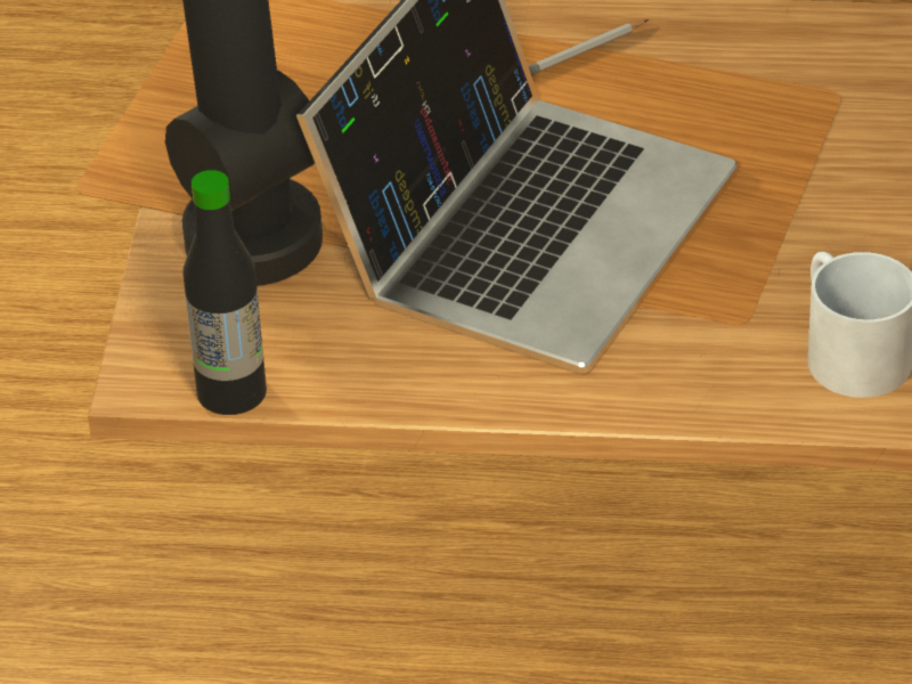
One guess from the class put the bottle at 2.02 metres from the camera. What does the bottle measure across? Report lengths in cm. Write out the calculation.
Depth ≈ 276.4 cm
Opposite edges: (186, 296), (256, 288)
Size in pixels = √((256 − 186)² + (296 − 288)²) = 70 px
Focal length ≈ 3350 px
Physical size = depth × size in pixels ÷ focal length = 276.4 × 70 ÷ 3350 = 5.8 cm
